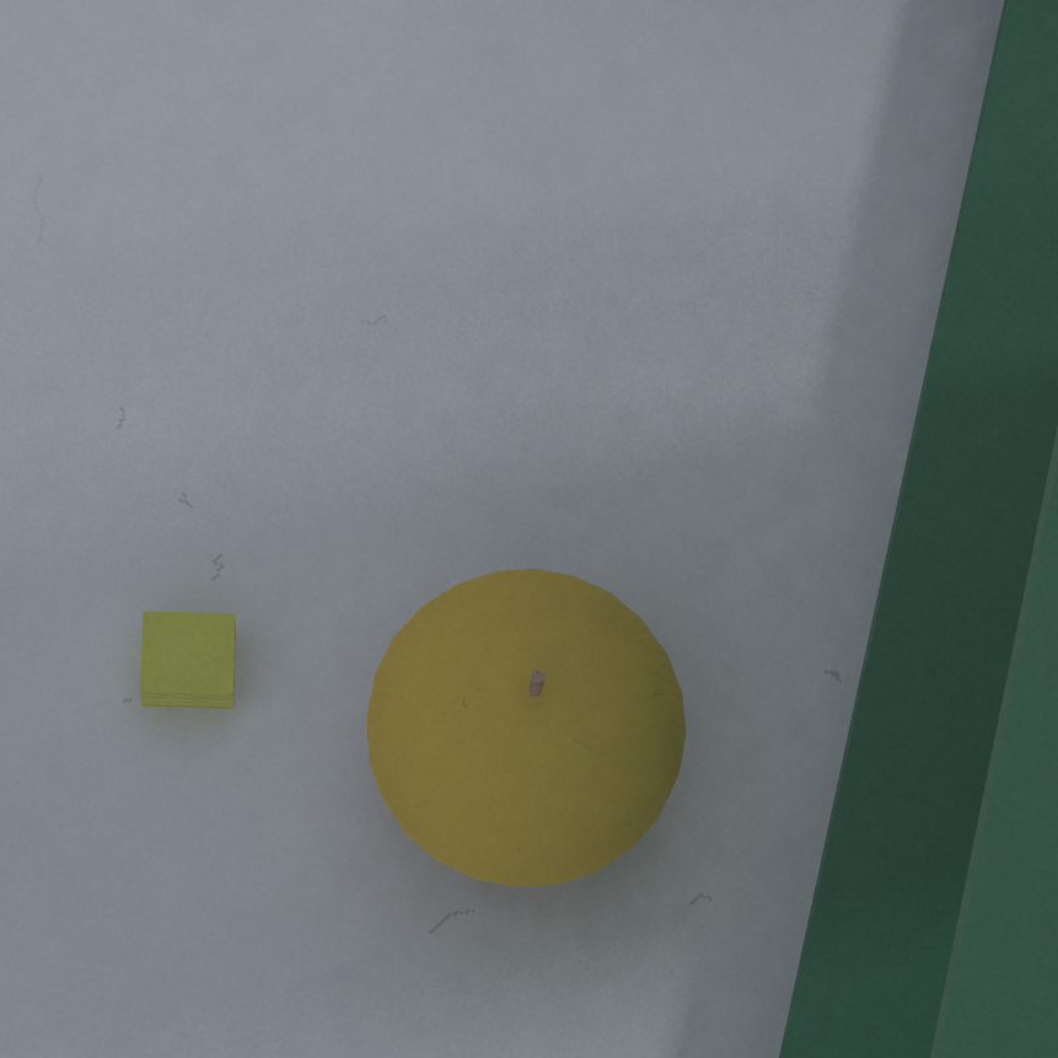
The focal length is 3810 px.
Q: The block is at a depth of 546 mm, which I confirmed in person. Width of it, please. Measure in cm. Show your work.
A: Depth ≈ 54.6 cm, as given
Opposite edges: (142, 658), (234, 661)
Size in pixels = √((234 - 142)² + (661 - 658)²) = 92 px
True size = depth · size in pixels / focal length = 54.6 · 92 / 3810 = 1.3 cm
